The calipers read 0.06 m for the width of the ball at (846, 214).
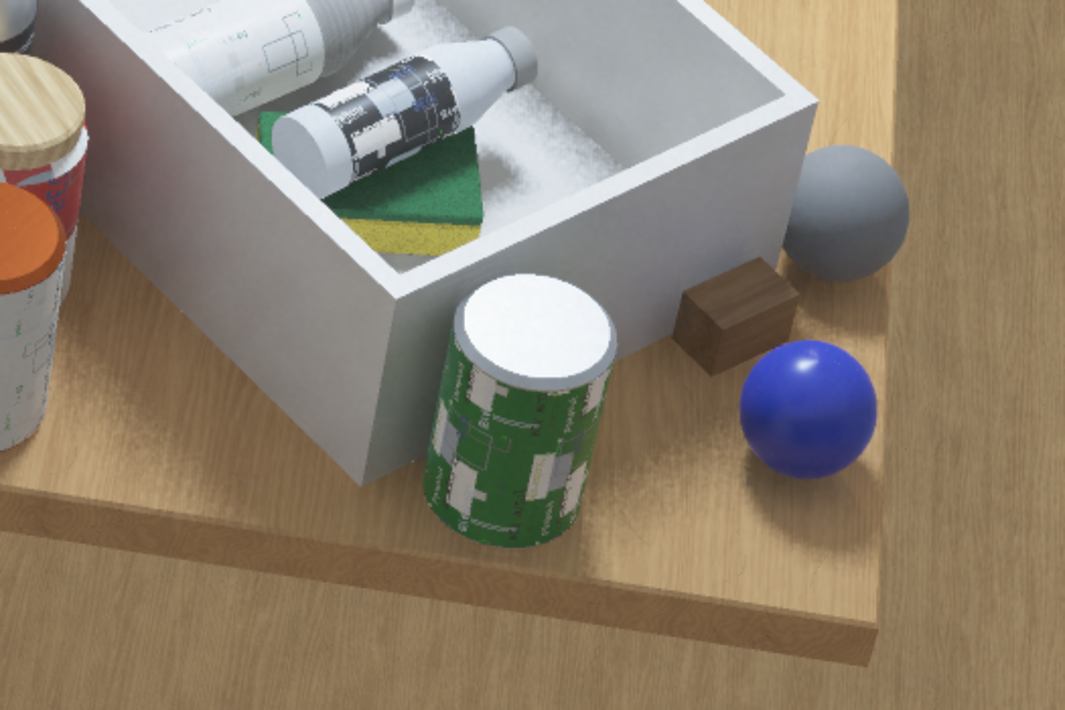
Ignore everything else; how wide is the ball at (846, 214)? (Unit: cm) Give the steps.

True size = 6.0 cm (from the question)
No estimate is needed, so the answer is 6.0 cm.
